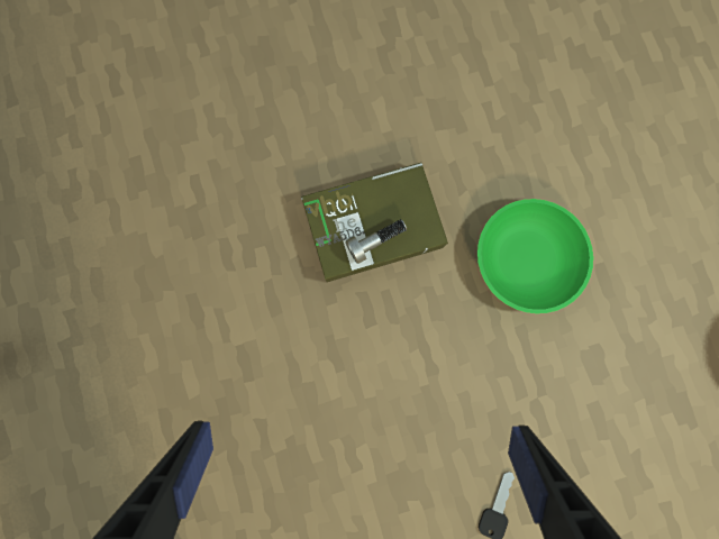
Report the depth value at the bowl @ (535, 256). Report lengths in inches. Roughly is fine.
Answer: approximately 15 inches
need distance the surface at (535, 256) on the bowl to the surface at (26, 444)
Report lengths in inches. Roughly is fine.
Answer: approximately 16 inches
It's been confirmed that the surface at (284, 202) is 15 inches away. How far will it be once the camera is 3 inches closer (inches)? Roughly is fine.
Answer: 12 inches
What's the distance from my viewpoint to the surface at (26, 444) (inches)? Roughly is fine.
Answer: approximately 14 inches
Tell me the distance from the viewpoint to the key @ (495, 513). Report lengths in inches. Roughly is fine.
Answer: approximately 14 inches
